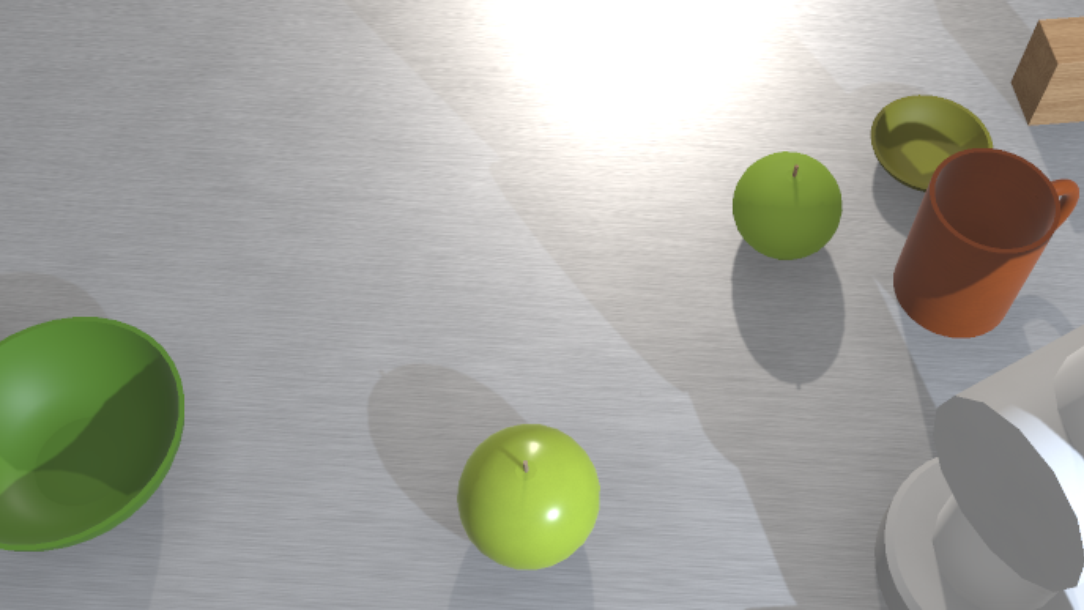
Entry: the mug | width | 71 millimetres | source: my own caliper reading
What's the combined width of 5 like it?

355 millimetres

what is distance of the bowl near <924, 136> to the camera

830 millimetres

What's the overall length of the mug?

121 millimetres

